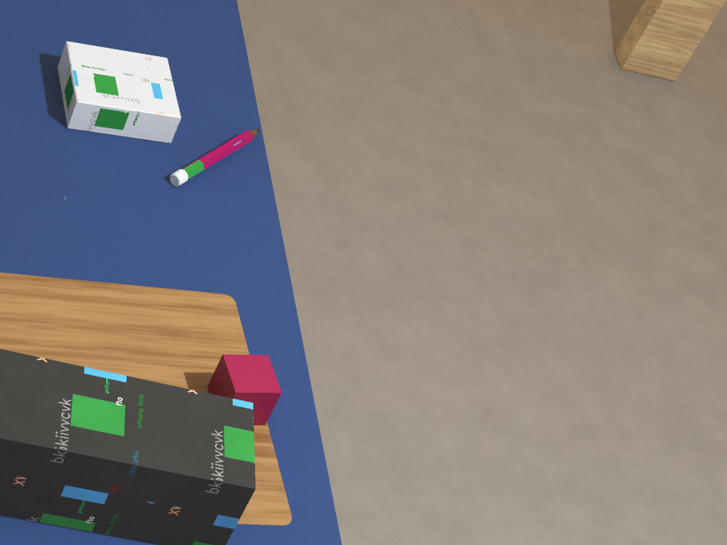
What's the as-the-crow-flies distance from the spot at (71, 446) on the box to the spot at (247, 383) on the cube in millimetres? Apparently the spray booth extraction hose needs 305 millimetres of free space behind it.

172

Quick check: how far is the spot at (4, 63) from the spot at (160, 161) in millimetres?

145

